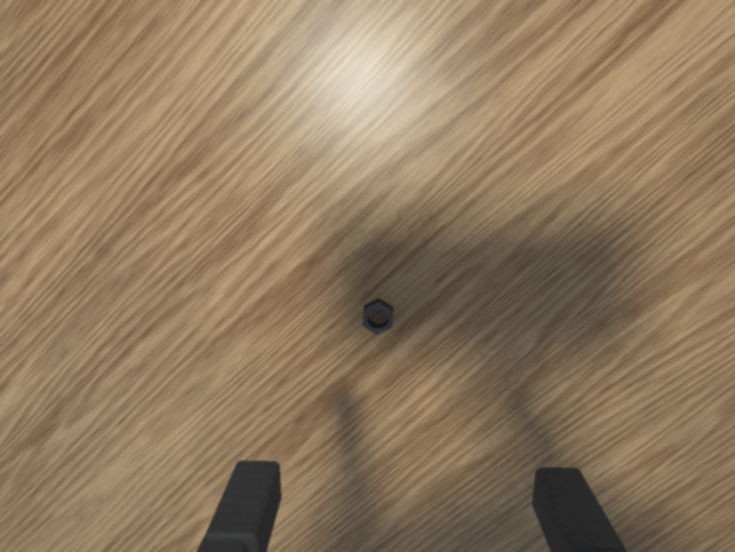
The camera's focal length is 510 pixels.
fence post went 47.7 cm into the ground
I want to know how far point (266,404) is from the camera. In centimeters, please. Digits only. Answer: 23.8
